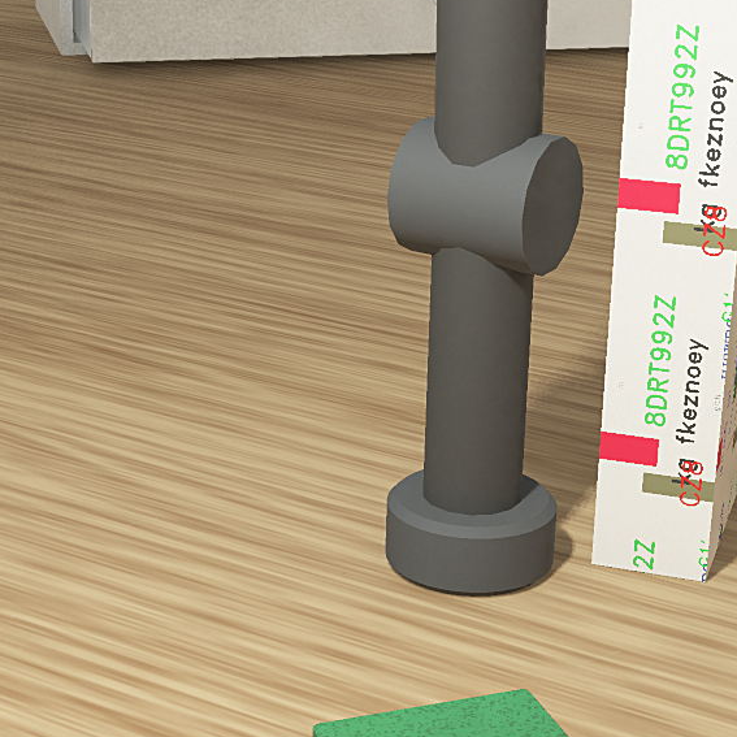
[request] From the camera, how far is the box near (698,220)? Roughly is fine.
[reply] 83 cm.
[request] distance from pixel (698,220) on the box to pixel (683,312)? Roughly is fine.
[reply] 4 cm.
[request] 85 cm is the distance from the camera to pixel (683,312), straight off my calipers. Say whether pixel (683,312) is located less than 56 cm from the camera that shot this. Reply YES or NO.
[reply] NO.
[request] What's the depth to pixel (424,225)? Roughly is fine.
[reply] 83 cm.
